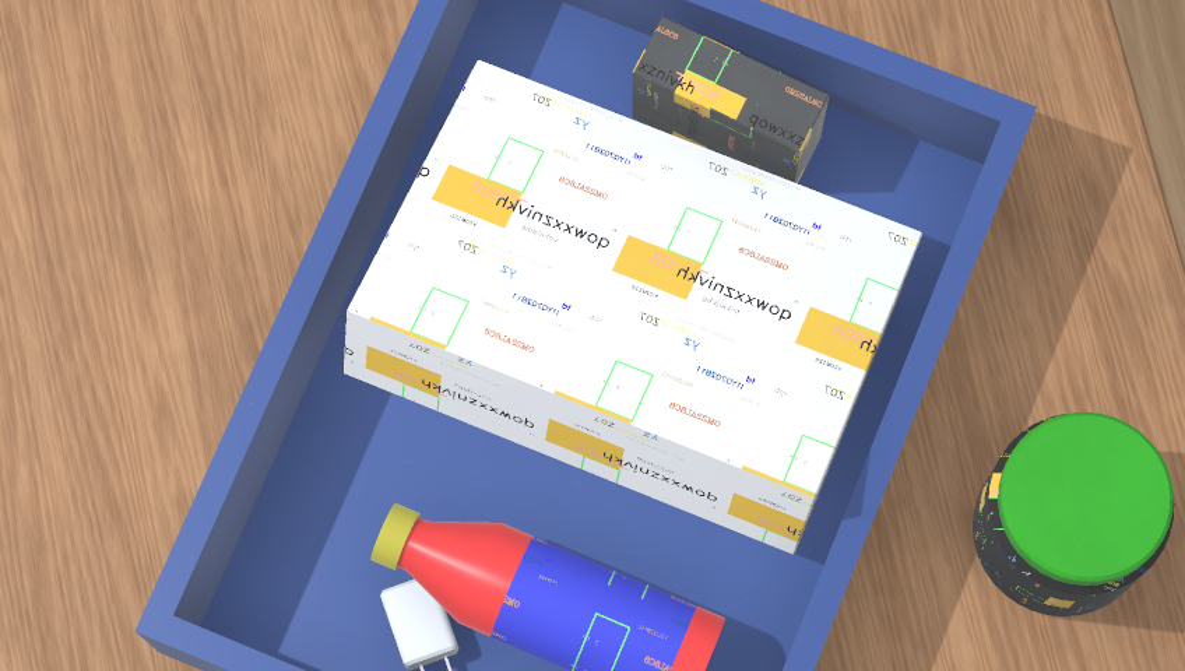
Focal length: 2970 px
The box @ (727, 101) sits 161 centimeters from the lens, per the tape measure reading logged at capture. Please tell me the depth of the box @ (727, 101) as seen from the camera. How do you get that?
Depth ≈ 161.0 cm (from the question)
Answer: 161.0 cm
